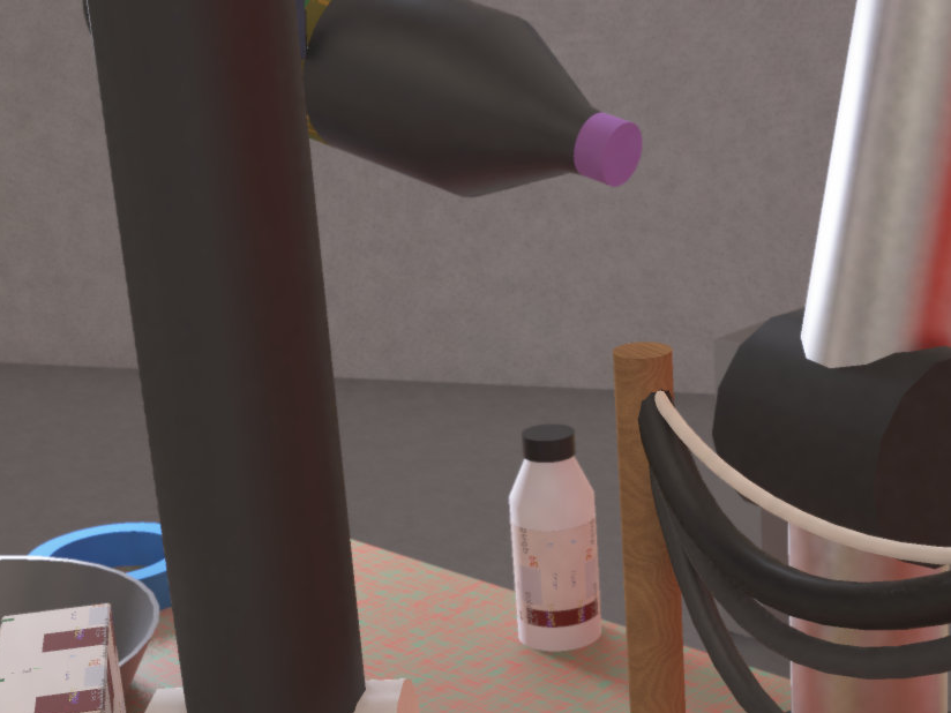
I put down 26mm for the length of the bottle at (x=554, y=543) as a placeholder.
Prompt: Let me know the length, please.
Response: 130mm.

